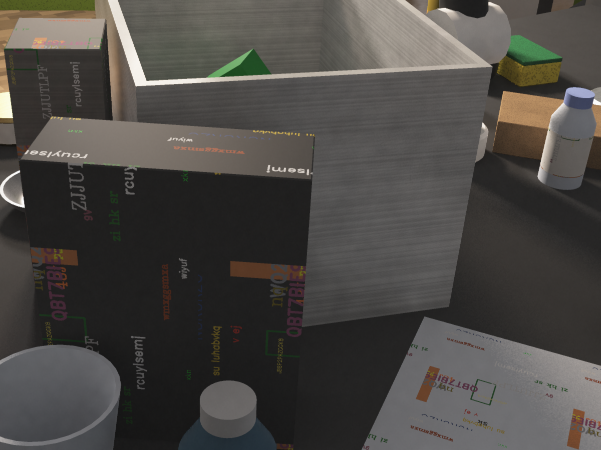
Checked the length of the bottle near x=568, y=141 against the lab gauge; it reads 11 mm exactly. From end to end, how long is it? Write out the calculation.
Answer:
11 mm can't be right, so I'll go by the picture.
Distance from the camera ≈ 91.7 cm
Edges: (557, 188), (582, 88)
Apparent size = √((582 − 557)² + (188 − 88)²) = 103 px
Focal length ≈ 840 px
Actual size = distance from the camera × apparent size ÷ focal length = 91.7 × 103 ÷ 840 = 11.2 cm
